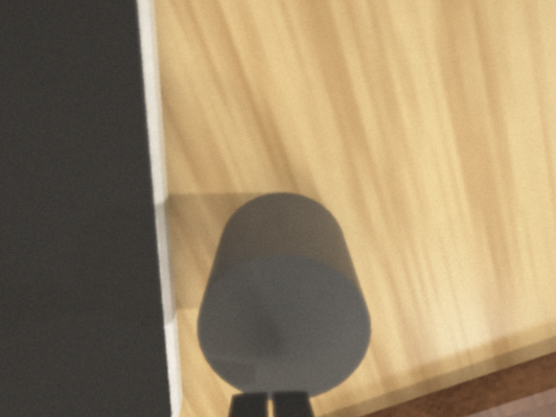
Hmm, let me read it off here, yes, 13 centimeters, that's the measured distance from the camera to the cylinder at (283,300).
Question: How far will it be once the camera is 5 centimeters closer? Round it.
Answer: 8 centimeters.

